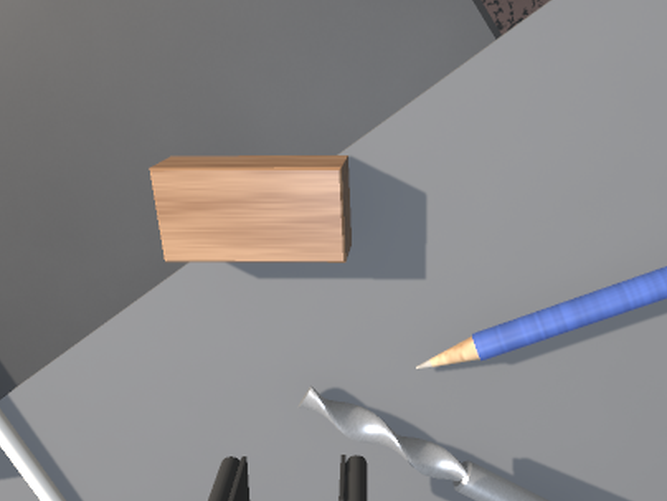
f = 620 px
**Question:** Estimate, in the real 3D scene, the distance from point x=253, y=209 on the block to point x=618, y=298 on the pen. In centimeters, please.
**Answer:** Around 10.4 cm.

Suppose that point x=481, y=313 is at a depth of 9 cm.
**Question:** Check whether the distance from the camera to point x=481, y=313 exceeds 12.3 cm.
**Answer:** No.

